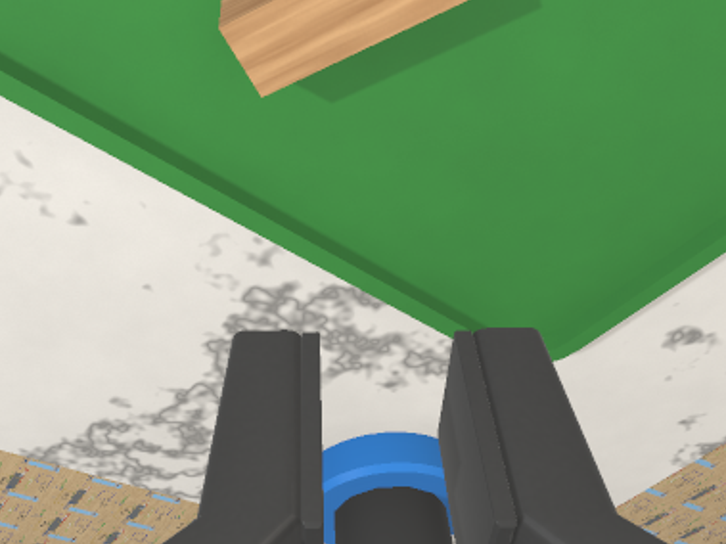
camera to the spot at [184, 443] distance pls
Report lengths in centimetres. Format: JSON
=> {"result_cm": 35.8}
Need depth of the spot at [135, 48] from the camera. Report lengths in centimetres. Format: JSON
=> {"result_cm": 21.2}
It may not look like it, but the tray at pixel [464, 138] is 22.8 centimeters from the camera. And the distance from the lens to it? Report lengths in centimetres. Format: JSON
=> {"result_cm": 22.8}
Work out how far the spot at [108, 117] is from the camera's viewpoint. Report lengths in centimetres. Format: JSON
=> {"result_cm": 20.8}
